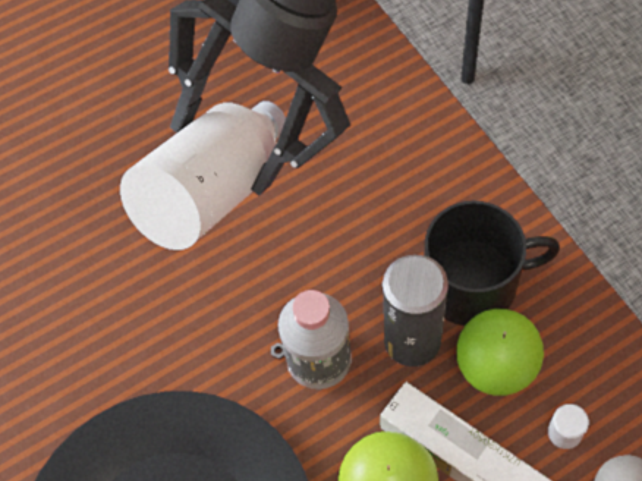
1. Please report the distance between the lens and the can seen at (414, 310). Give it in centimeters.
87 centimeters
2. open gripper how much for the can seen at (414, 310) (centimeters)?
4.9 centimeters
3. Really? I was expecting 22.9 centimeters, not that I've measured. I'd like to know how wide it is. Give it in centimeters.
4.9 centimeters
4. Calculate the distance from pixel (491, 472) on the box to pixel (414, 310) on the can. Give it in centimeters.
15.9 centimeters
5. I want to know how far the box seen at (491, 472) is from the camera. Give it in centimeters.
90.8 centimeters
